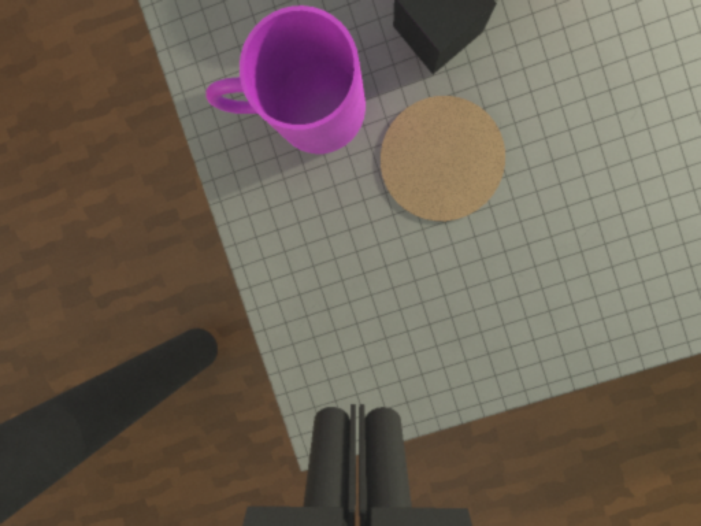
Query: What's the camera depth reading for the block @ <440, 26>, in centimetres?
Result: About 35.3 cm
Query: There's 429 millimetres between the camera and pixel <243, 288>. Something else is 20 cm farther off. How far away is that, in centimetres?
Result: 62.9 cm
